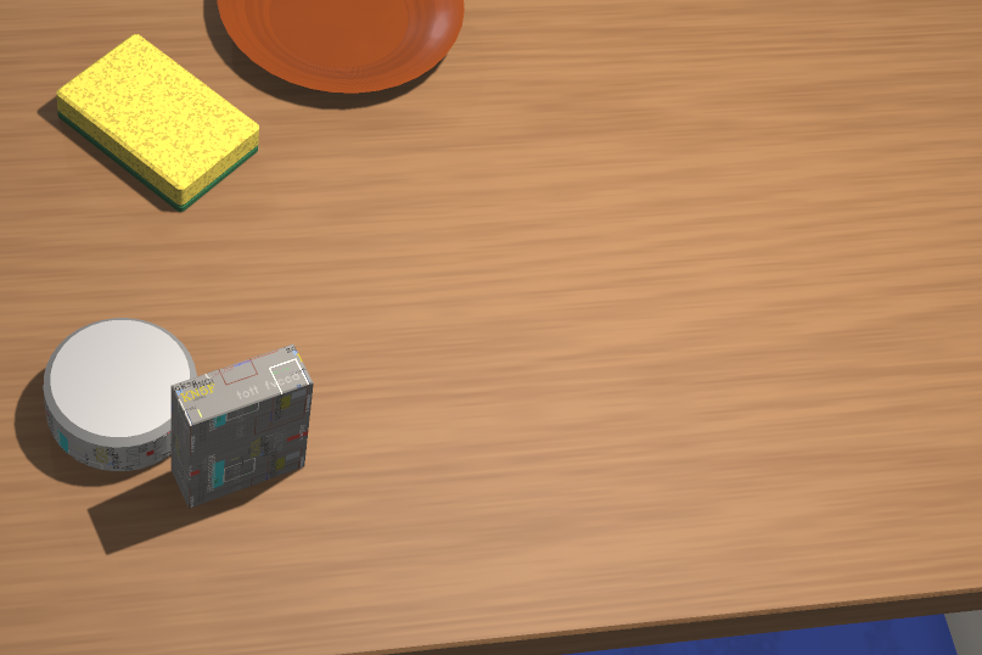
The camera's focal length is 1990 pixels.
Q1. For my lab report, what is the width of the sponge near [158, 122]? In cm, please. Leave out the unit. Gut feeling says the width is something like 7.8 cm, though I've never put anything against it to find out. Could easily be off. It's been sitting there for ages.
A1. 7.5

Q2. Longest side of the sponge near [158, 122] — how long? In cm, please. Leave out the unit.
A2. 11.3

